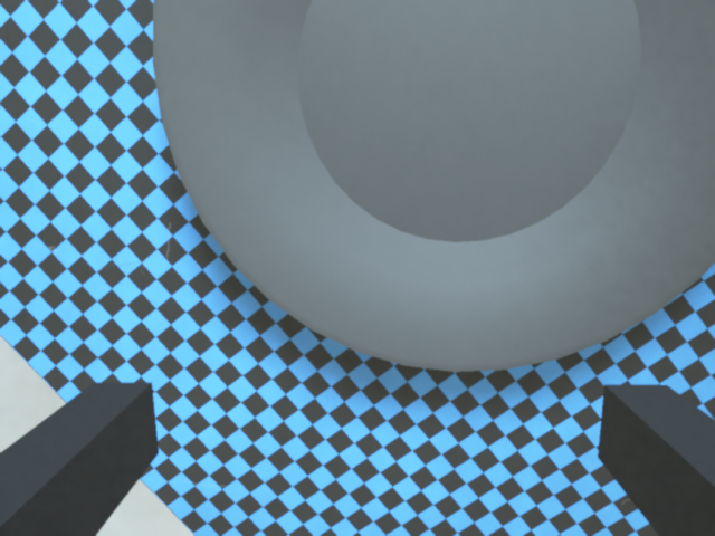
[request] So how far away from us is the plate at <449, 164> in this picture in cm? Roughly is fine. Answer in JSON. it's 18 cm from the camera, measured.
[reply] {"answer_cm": 18}
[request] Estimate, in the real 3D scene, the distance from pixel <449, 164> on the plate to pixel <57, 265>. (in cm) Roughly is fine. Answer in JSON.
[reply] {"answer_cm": 16}
